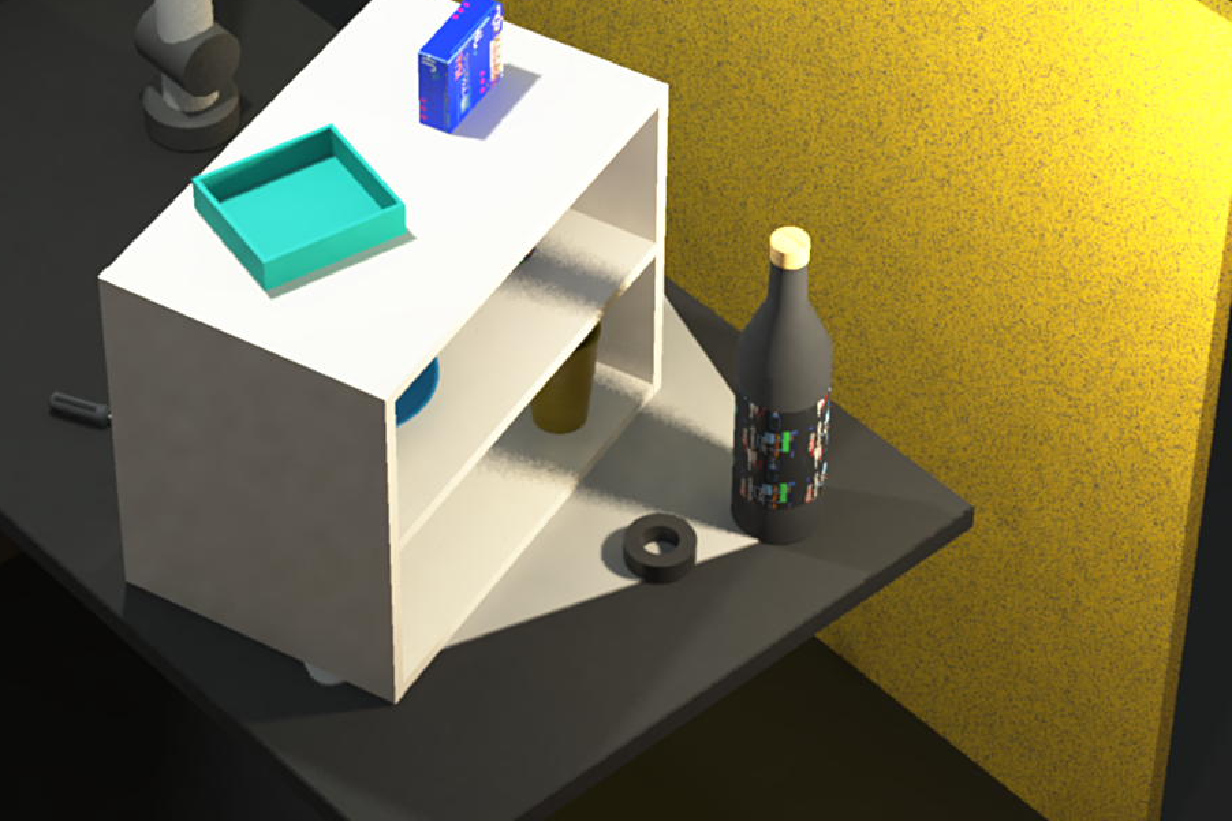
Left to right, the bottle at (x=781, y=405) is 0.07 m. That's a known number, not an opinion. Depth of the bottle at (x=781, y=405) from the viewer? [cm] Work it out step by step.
Actual size ≈ 7.0 cm (as stated)
Edge pixels: (736, 382), (829, 387)
Size in pixels = sqrt((829 - 736)^2 + (387 - 382)^2) = 93 px
Focal length ≈ 4640 px
Depth = focal length * actual size / size in pixels = 4640 * 7.0 / 93 = 349.2 cm
